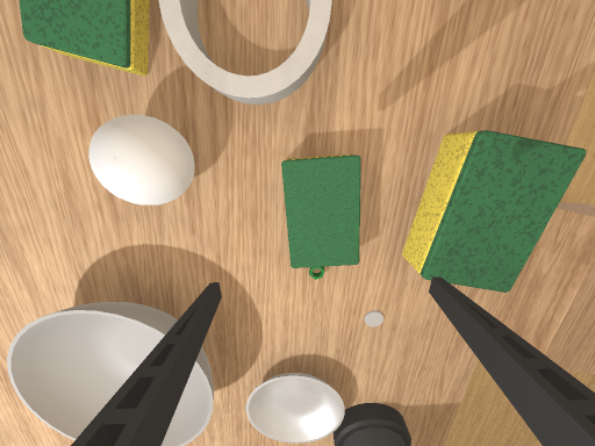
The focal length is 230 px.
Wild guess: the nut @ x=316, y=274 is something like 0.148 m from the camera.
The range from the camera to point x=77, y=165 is 0.185 m.
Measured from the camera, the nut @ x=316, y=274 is 0.21 m away.
